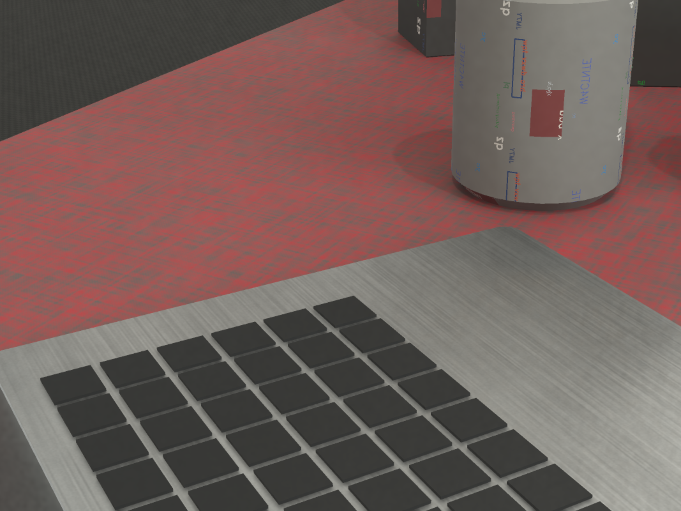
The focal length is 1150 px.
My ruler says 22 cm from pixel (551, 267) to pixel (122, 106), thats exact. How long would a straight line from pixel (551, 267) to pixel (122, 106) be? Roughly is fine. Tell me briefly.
22 cm

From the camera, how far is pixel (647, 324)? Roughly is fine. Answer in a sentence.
That's 28 cm.

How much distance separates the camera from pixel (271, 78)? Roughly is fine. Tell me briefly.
Depth: 49 cm.

